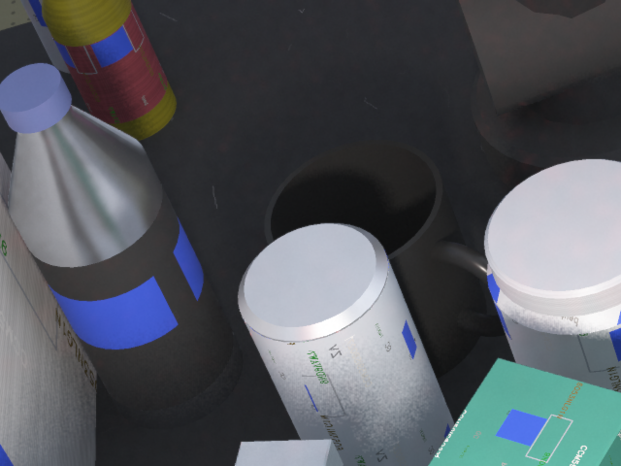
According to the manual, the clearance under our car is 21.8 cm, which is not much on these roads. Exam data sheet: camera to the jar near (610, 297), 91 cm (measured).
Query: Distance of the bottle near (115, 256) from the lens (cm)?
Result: 102.9
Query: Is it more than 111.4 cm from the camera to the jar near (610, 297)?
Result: No.
